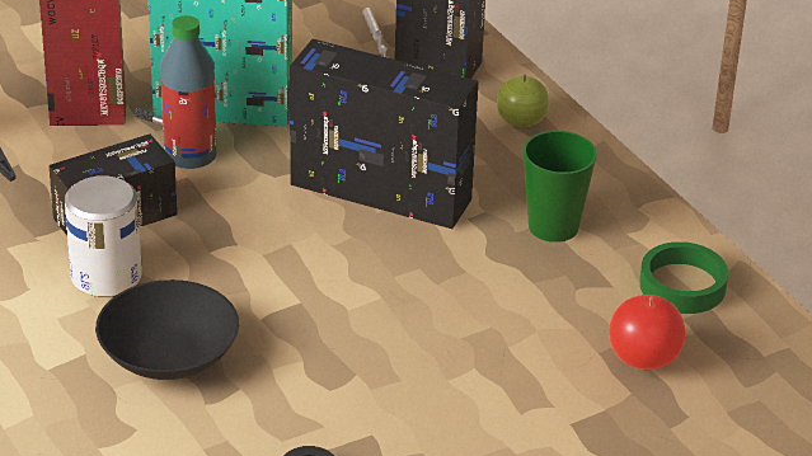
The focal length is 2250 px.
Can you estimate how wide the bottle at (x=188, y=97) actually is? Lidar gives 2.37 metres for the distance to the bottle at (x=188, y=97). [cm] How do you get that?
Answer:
Distance from the camera ≈ 237.0 cm (from the question)
Opposite edges: (161, 93), (213, 91)
Size in the image = √((213 - 161)² + (93 - 91)²) = 52 px
Actual size = distance from the camera × size in the image / focal length = 237.0 × 52 / 2250 = 5.5 cm
